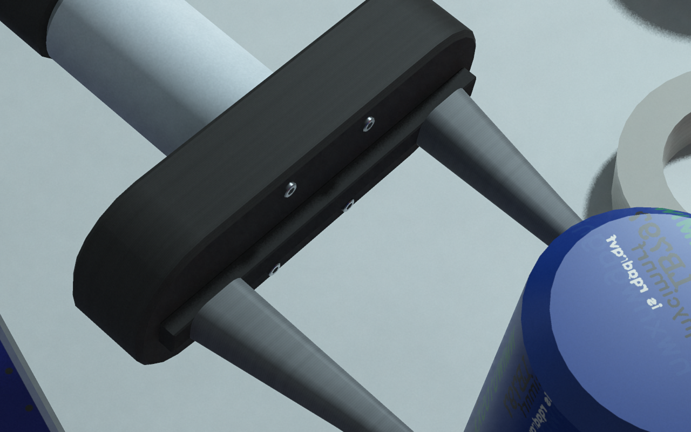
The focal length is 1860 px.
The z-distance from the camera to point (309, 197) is 55 cm.
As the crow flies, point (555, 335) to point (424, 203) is 33 cm.
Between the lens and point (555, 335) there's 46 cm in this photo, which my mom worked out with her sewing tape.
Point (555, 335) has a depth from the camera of 46 cm.
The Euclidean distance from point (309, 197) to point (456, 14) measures 32 cm.
